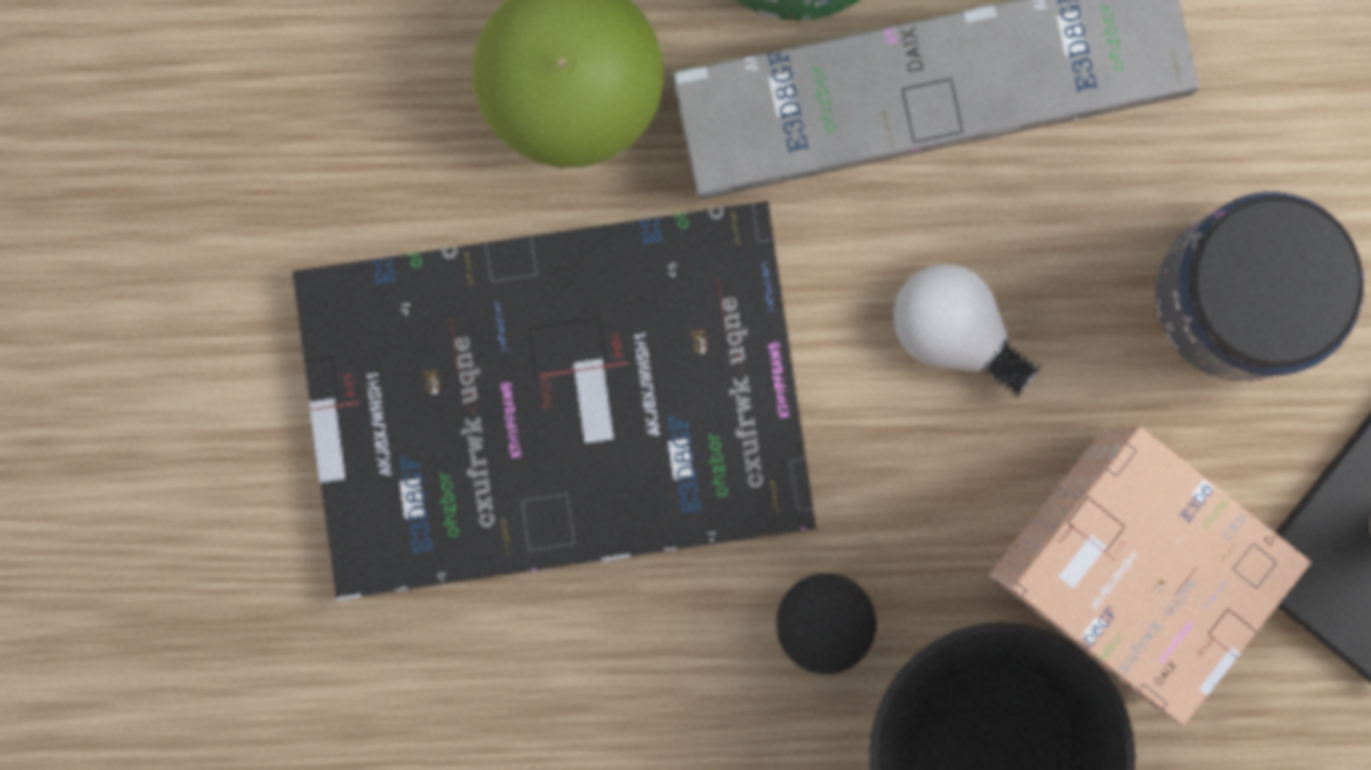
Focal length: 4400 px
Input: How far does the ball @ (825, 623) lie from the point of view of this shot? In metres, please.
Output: ~1.56 metres
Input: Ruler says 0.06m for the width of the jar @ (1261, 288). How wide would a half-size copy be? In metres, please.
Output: 0.03 metres
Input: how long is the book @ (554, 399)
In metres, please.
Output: ~0.17 metres
